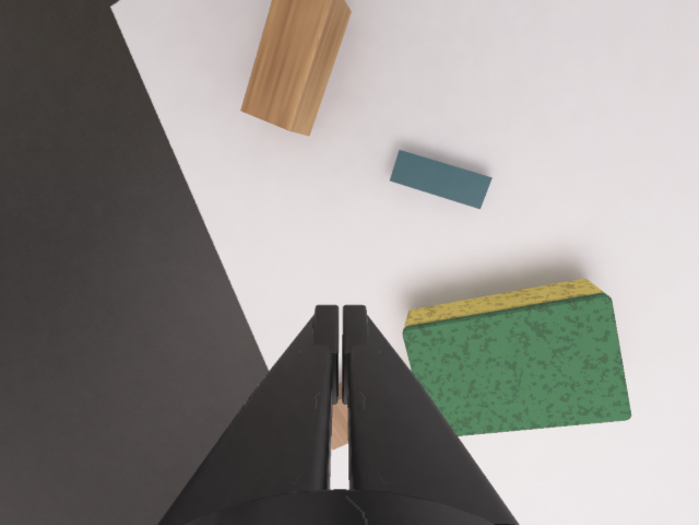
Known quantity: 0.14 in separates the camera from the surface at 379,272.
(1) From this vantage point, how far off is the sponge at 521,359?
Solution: 8 in
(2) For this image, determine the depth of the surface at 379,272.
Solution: 0.14 in can't be right. It looks like about 10 in.
